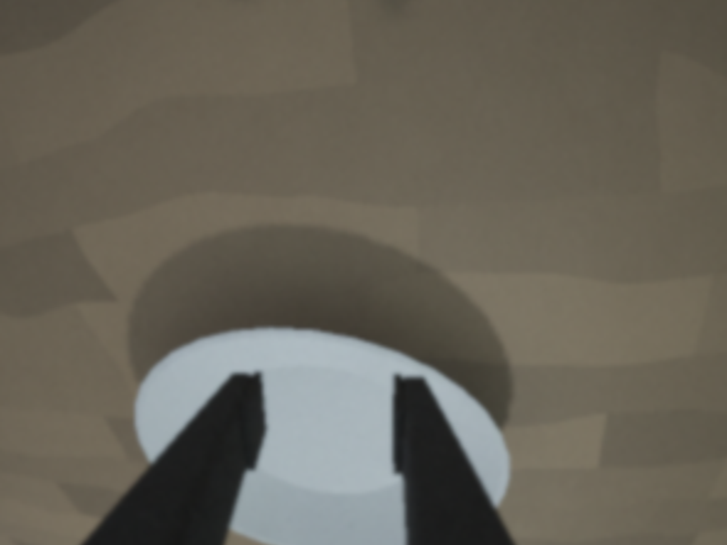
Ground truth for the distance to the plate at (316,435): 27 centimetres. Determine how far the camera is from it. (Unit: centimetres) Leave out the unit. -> 27
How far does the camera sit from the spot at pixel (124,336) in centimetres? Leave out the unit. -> 25.4
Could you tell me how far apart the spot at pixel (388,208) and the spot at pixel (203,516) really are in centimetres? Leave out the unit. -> 12.9
